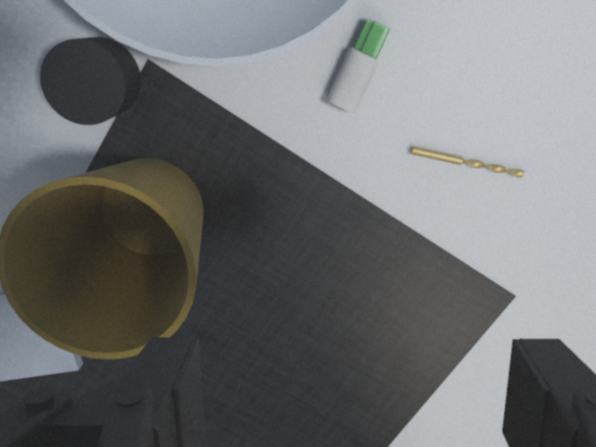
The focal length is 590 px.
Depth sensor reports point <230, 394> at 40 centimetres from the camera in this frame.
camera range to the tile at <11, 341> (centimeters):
38
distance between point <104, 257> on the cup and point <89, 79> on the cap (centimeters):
10
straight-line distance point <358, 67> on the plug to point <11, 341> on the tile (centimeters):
27
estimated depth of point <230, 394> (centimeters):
40
